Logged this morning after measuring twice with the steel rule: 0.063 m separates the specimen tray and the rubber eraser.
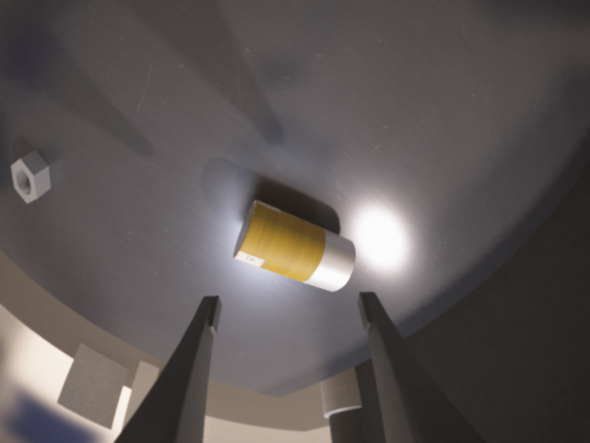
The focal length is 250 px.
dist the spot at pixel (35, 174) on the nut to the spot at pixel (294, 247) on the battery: 0.18 m
